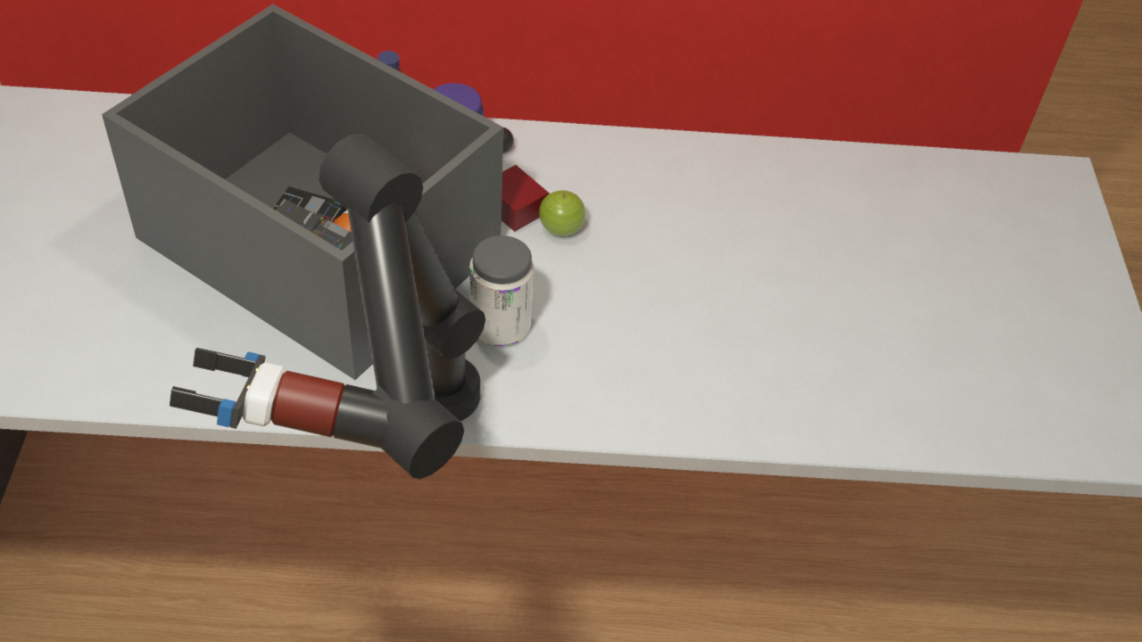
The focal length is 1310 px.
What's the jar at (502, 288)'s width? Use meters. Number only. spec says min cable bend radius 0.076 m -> 0.08
